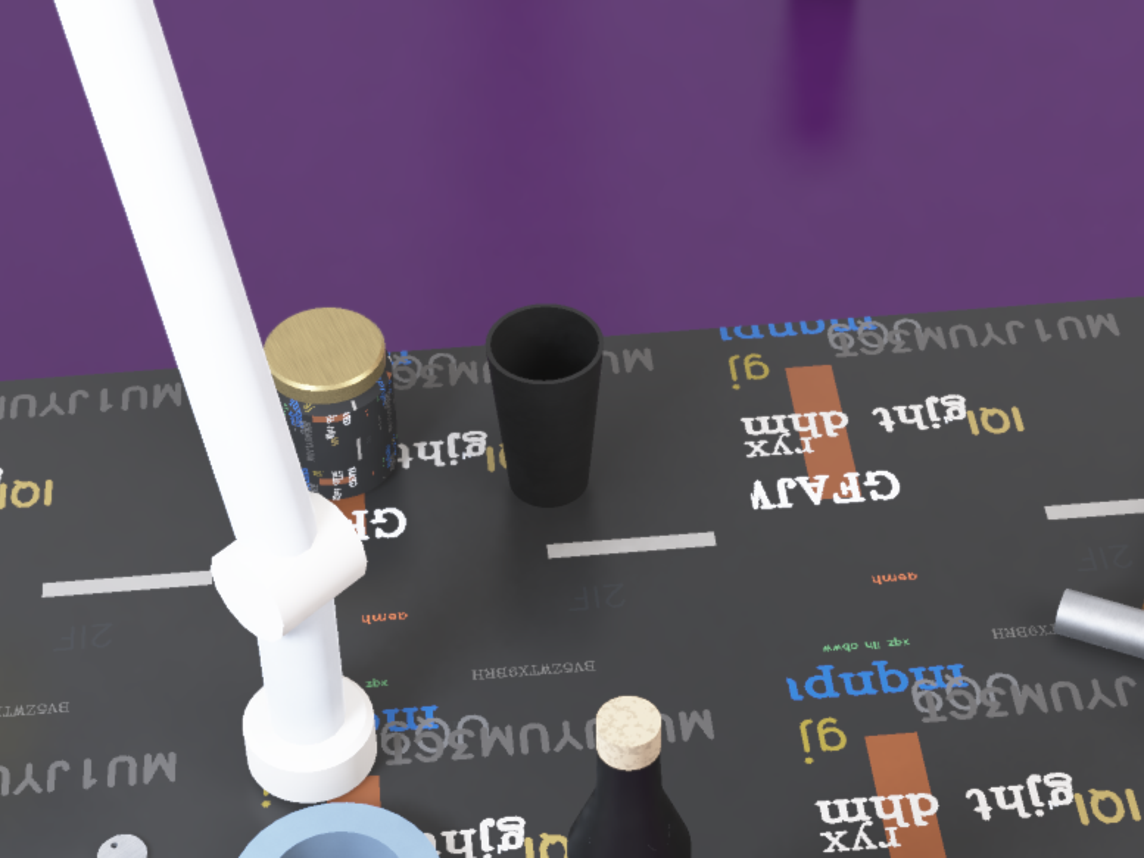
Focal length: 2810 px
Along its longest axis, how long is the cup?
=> about 0.4 feet
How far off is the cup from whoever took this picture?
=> about 5.4 feet
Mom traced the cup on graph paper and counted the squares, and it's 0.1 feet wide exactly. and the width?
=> 0.1 feet
